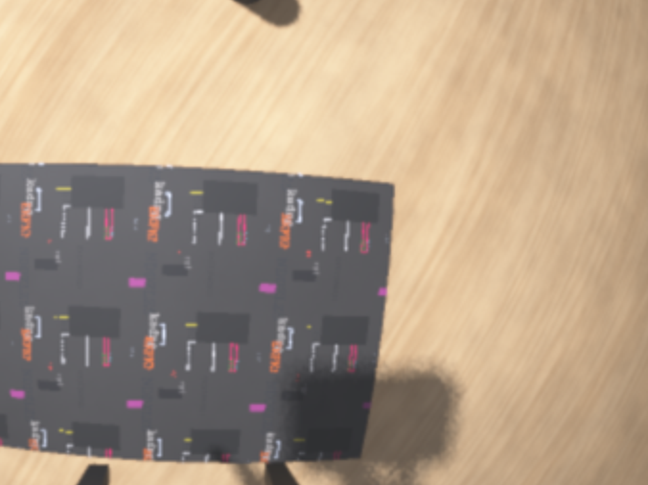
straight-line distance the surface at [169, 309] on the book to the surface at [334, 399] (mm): 89
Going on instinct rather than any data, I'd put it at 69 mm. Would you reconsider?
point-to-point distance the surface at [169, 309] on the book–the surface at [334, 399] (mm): 89
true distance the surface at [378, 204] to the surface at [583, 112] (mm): 197
